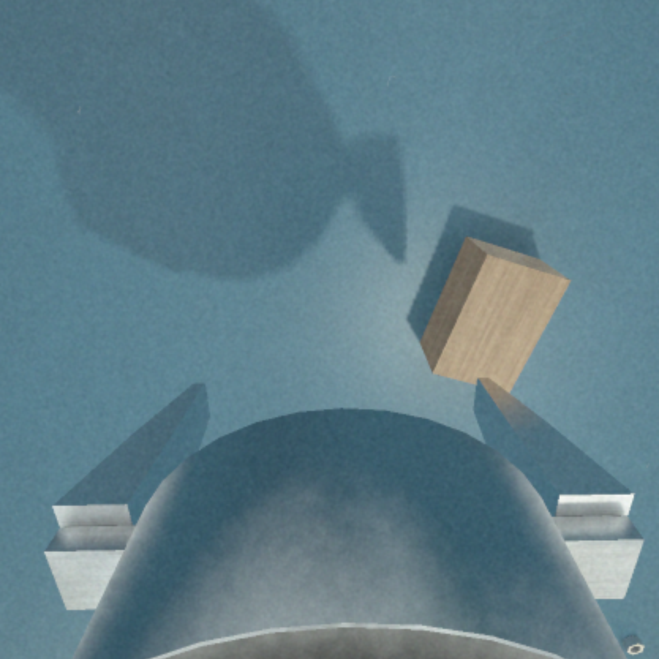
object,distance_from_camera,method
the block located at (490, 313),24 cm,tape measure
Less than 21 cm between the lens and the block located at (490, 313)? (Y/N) N
